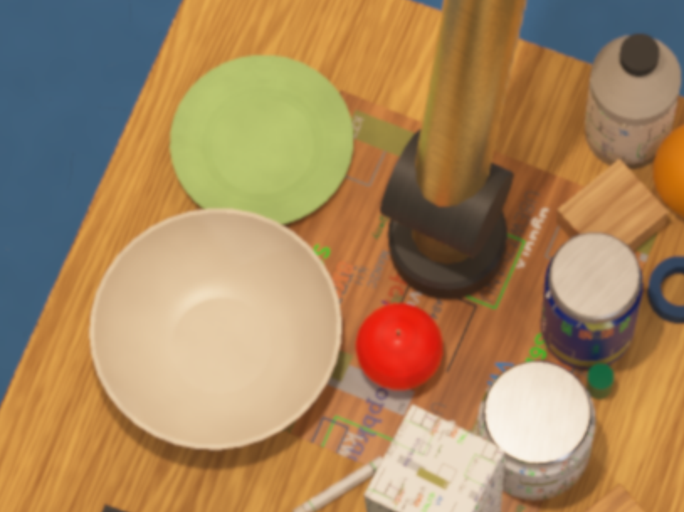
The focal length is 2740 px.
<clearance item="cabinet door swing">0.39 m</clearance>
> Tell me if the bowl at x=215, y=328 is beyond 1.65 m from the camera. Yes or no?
yes
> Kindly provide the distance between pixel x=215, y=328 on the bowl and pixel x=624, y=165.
0.35 m
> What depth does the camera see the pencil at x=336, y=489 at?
2.1 m
